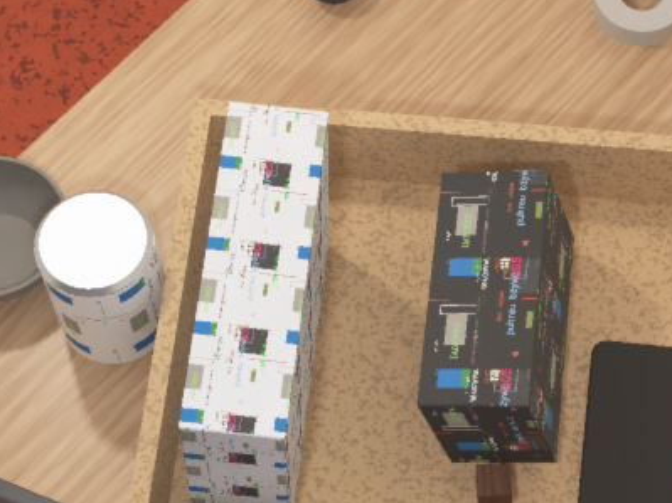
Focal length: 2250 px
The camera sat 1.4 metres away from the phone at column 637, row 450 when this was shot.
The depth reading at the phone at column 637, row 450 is 1.4 metres.
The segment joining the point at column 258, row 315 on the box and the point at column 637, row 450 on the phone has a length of 0.3 metres.
